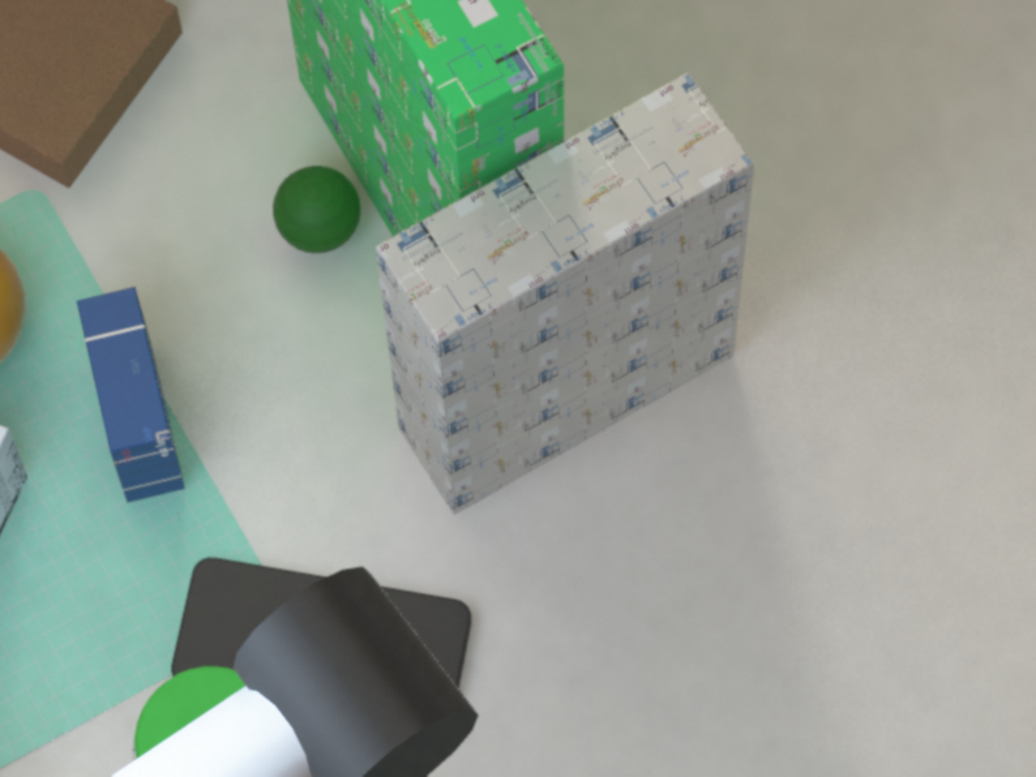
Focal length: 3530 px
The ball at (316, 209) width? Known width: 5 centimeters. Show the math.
Physical size ≈ 5.0 cm (given)
No estimate is needed, so the answer is 5.0 cm.
